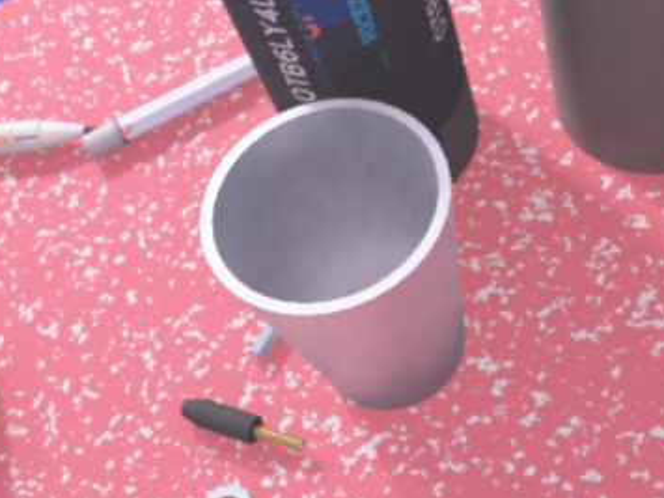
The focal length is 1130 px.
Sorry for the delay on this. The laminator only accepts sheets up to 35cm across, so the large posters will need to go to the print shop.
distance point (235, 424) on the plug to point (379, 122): 11.1cm
